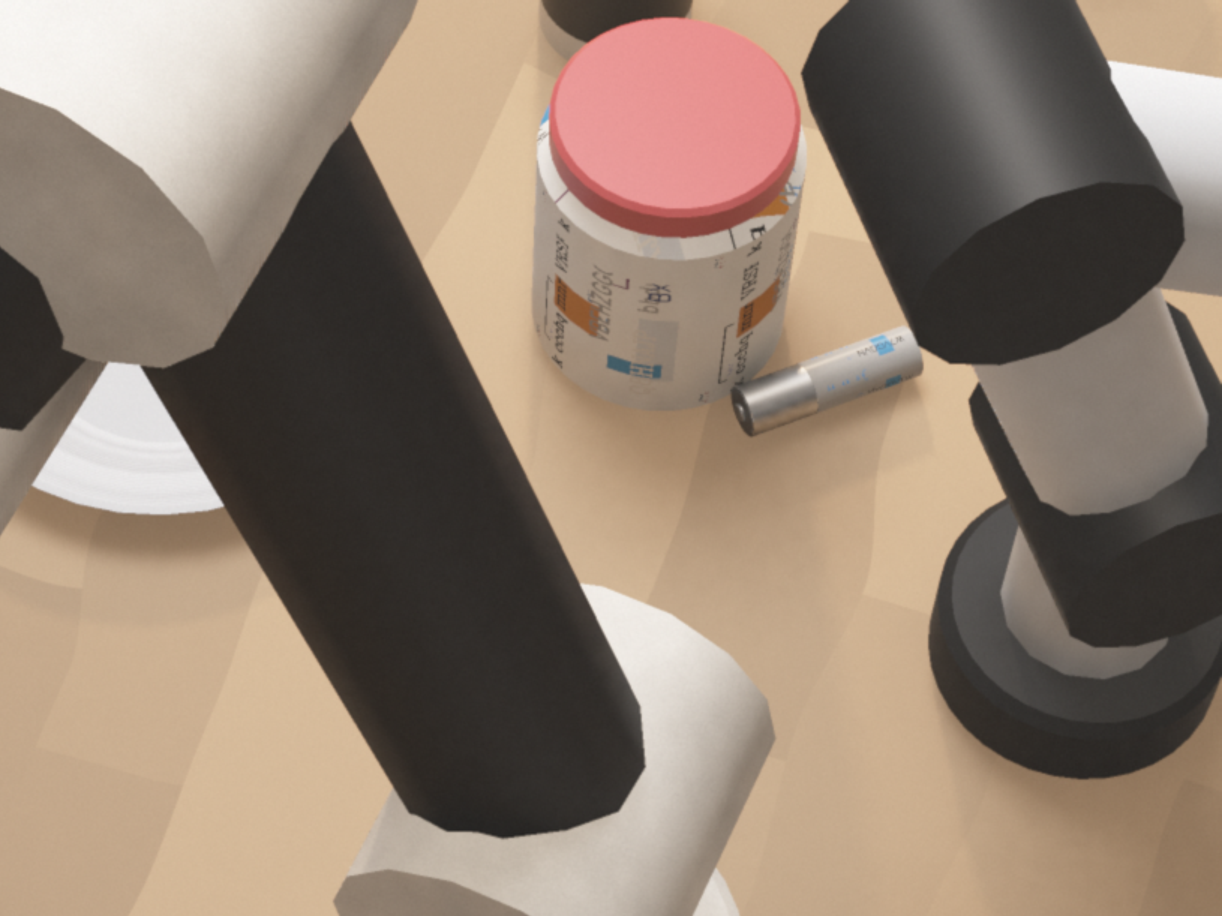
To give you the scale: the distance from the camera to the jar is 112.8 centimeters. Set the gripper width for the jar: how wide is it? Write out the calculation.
Distance from the camera = 112.8 cm (your figure)
Opposite edges: (536, 209), (798, 219)
Size in pixels = sqrt((798 - 536)^2 + (219 - 209)^2) = 262 px
Focal length: about 3460 px
True size = distance from the camera * size in pixels / focal length = 112.8 * 262 / 3460 = 8.5 cm
